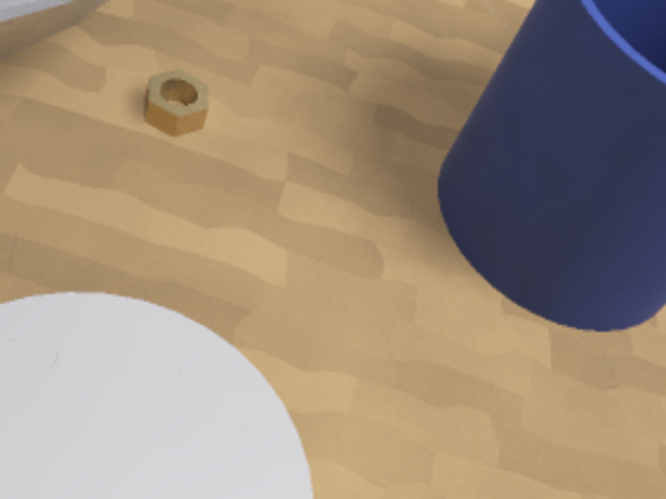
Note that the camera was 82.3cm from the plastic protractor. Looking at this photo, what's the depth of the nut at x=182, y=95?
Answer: Approximately 26cm.
